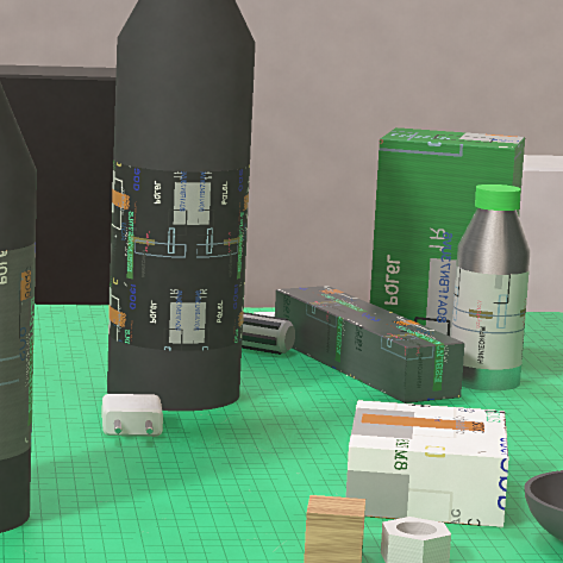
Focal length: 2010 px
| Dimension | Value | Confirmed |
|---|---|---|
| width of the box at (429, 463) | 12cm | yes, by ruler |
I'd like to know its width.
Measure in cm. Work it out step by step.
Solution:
True span = 12.0 cm, as given
So the width is 12.0 cm.
